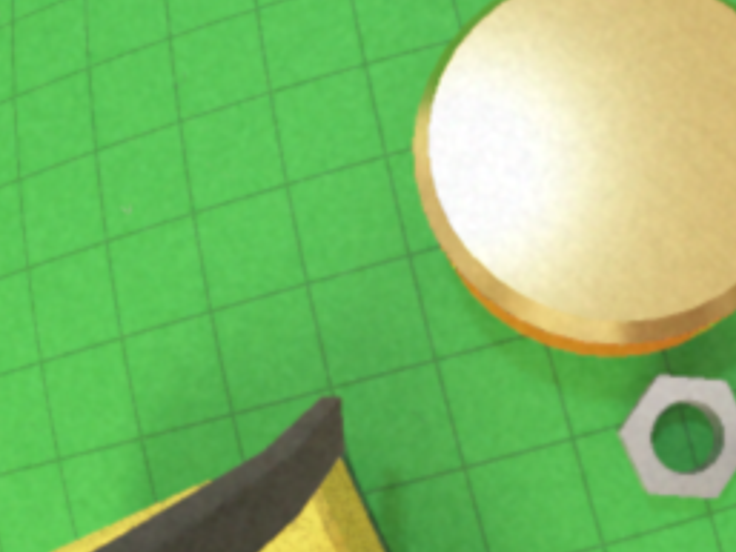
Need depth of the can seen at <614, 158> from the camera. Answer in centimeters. 16.8
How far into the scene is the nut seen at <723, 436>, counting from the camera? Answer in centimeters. 17.5
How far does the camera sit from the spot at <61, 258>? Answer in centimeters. 22.9
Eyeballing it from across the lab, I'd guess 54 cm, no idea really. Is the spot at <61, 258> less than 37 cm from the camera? Yes.
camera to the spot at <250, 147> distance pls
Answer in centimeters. 22.3
